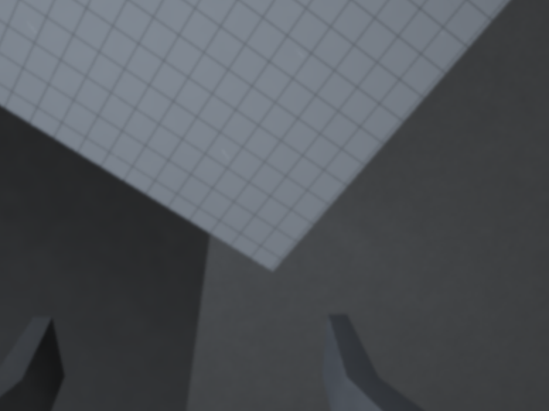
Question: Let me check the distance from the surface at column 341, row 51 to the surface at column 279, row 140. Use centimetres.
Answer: 10.7cm.

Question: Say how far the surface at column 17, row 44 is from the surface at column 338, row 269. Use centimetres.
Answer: 131cm.

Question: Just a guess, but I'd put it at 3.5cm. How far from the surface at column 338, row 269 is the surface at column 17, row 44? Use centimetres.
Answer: 131cm.

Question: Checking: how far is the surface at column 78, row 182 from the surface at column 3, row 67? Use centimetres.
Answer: 41.2cm.

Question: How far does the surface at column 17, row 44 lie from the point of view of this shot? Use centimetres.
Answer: 50.6cm.

